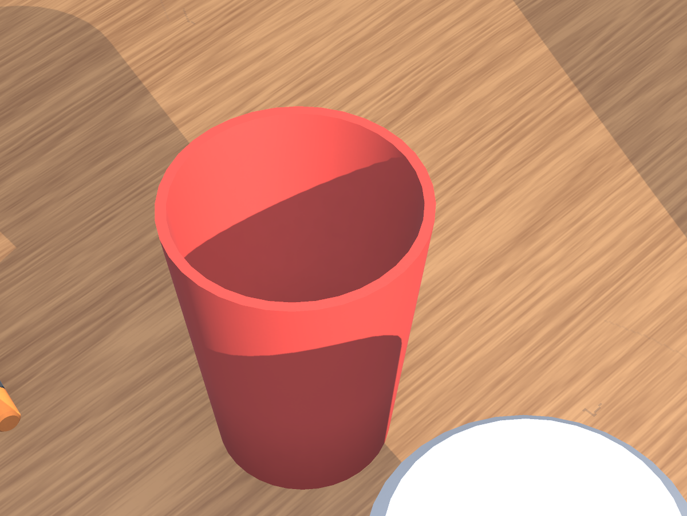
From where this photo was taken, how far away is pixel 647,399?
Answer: The depth of pixel 647,399 is 54 cm.
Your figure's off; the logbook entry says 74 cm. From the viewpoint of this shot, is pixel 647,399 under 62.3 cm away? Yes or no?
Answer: No
